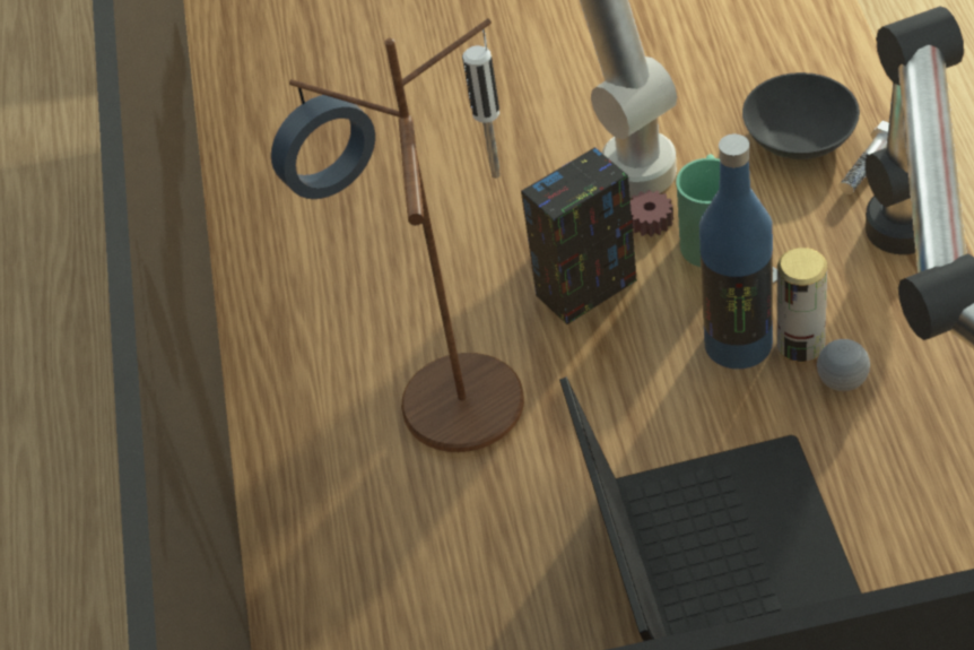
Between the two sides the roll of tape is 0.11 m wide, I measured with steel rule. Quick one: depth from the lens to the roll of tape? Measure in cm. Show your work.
Physical span = 11.0 cm (given)
Edge pixels: (285, 183), (360, 108)
Apparent span = sqrt((360 - 285)^2 + (183 - 108)^2) = 106 px
Focal length: about 1890 px
Distance from the camera = focal length * physical span / apparent span = 1890 * 11.0 / 106 = 196.1 cm
